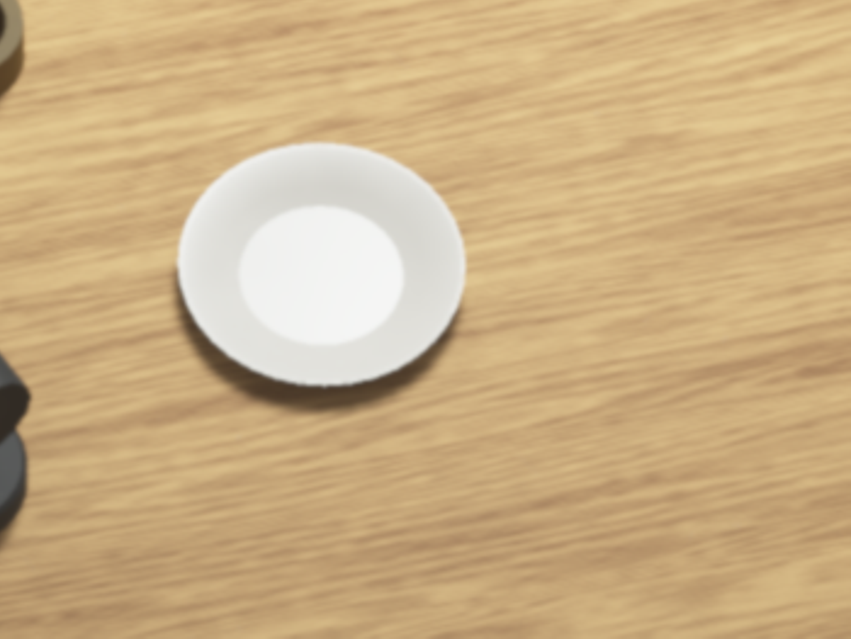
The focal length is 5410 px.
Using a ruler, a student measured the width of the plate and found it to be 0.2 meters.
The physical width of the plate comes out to 0.2 meters.
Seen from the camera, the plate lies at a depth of 3.9 meters.
